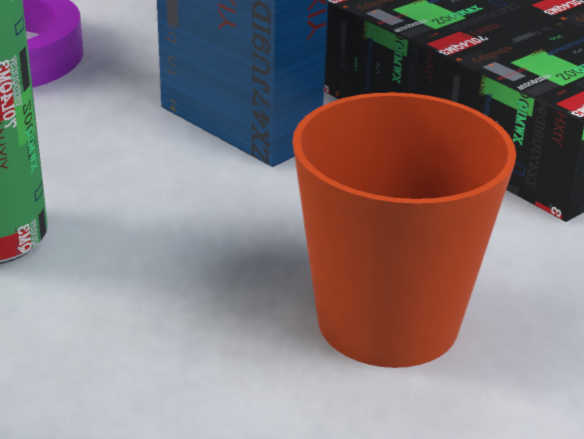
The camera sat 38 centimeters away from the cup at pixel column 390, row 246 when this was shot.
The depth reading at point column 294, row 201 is 51.3 centimeters.
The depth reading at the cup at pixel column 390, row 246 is 38 centimeters.
